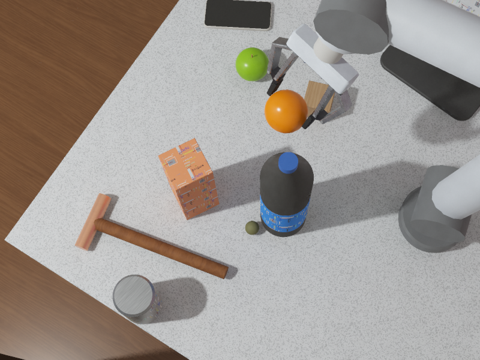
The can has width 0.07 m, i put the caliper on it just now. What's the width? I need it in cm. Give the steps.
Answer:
Real size = 7.0 cm (from the question)
Answer: 7.0 cm
